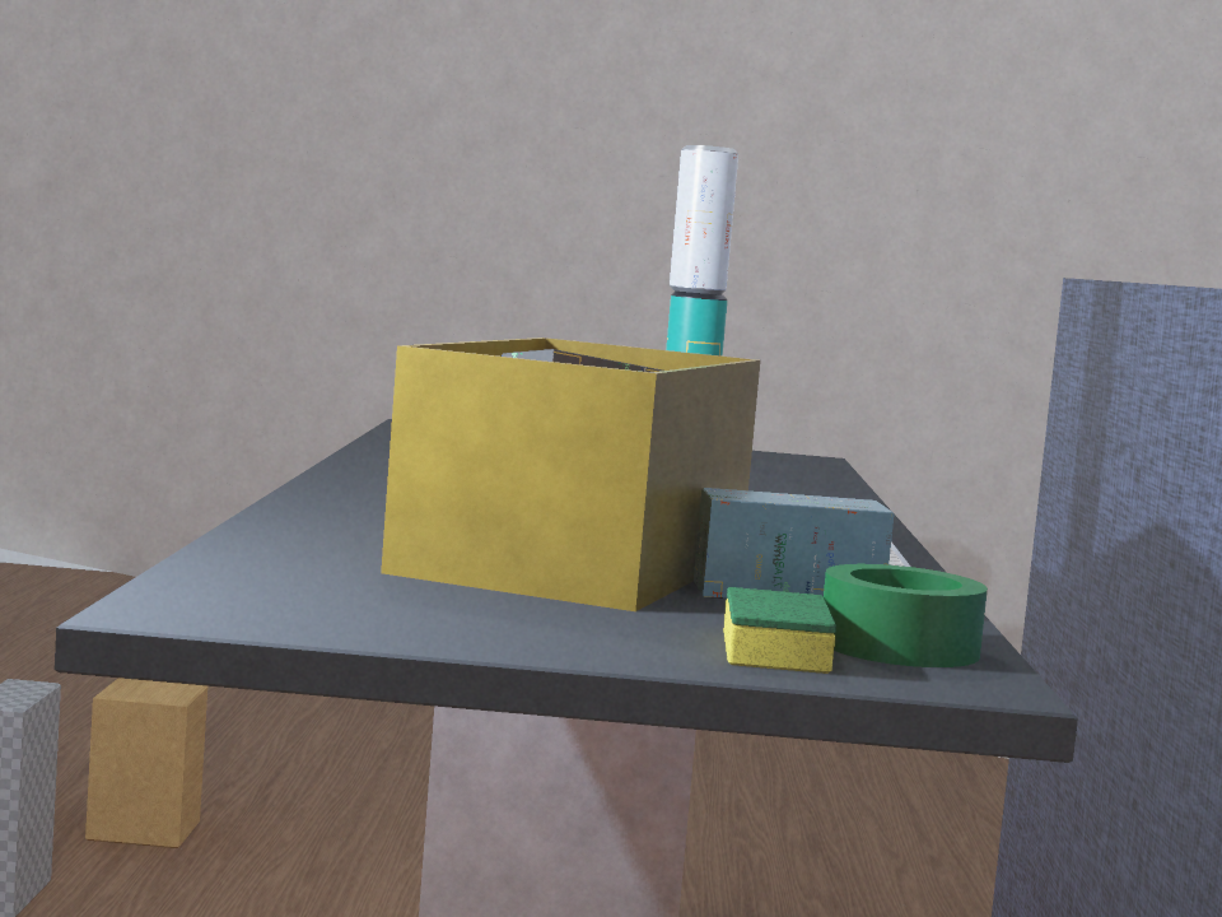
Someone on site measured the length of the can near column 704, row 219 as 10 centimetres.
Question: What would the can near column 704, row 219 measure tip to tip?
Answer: 10 centimetres

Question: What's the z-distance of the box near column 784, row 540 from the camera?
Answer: 104 centimetres

